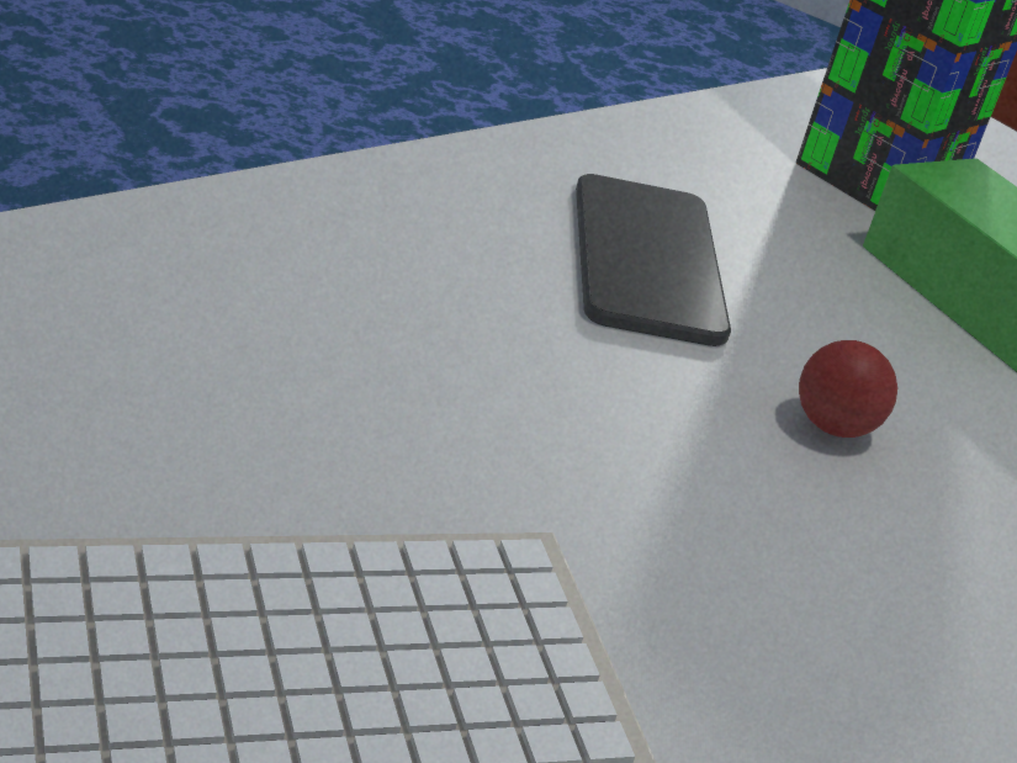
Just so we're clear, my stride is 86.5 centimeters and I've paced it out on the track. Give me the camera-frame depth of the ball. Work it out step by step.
True size ≈ 4.3 cm
Opposite edges: (799, 388), (896, 388)
Size in the image = 896 - 799 = 97 px
Focal length ≈ 1740 px
Distance = focal length * true size / size in the image = 1740 * 4.3 / 97 = 77.1 cm
